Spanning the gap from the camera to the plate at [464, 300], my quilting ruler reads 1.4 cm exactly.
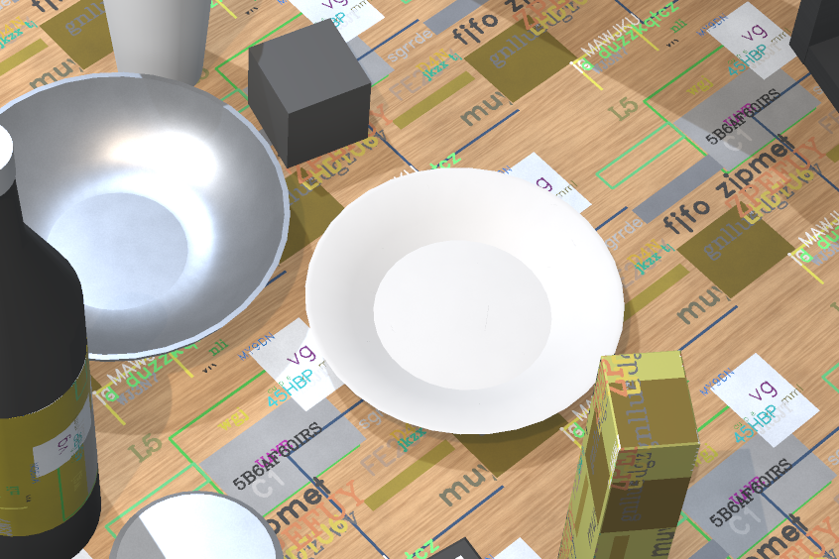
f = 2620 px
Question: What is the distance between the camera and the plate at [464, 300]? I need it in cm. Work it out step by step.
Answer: 1.4 cm can't be right, so I'll go by the picture.
Real size ≈ 16.6 cm
Edge pixels: (305, 300), (623, 300)
Size in pixels = 623 - 305 = 318 px
Distance = focal length * real size / size in pixels = 2620 * 16.6 / 318 = 136.8 cm
